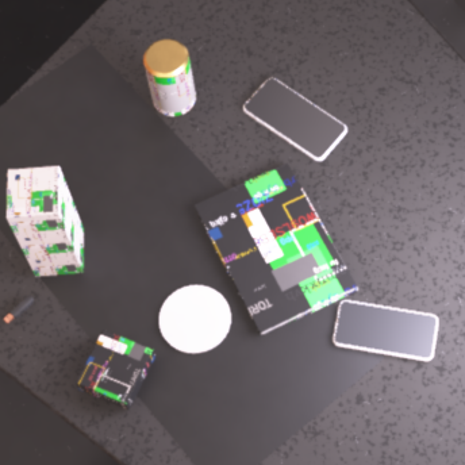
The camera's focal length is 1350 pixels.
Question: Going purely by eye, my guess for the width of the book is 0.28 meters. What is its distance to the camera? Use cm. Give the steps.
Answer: Real size ≈ 15.1 cm
Endpoints: (229, 271), (321, 223)
Size in pixels = √((321 - 229)² + (271 - 223)²) = 104 px
Distance = focal length · real size / size in pixels = 1350 · 15.1 / 104 = 196.0 cm
